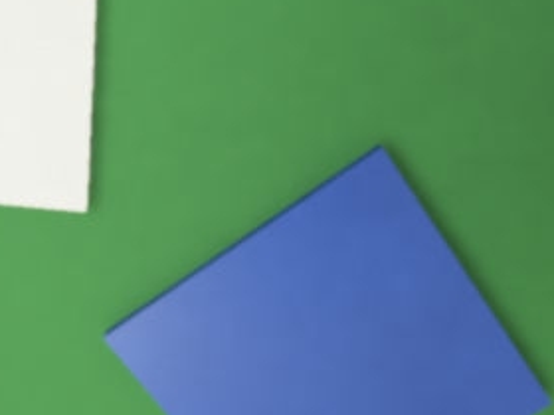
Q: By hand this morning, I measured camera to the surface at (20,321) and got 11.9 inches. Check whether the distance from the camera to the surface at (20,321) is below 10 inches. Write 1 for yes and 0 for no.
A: 0
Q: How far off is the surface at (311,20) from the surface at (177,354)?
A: 5.5 inches
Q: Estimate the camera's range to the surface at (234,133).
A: 11.3 inches
